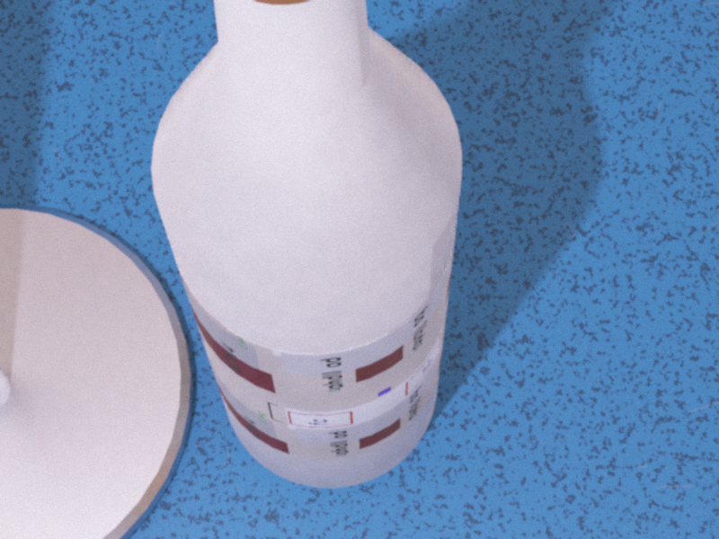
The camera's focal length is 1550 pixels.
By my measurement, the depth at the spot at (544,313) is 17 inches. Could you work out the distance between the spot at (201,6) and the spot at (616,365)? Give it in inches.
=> 6.5
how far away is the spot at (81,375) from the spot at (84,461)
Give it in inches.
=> 0.9
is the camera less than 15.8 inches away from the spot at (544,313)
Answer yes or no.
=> No.
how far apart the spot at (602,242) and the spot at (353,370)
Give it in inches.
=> 5.5
